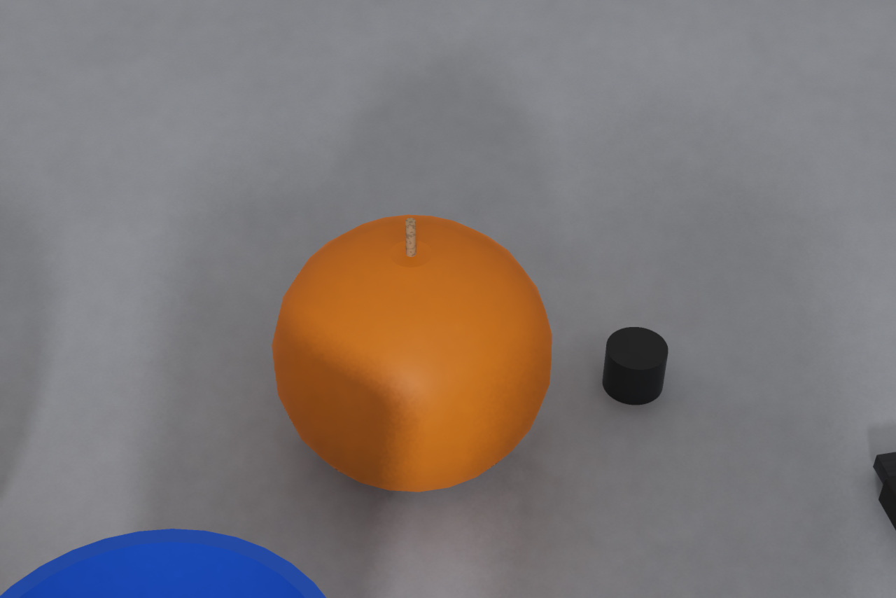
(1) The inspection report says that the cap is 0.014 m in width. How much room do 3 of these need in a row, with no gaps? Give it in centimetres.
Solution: 4.2
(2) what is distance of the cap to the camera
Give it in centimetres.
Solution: 31.4
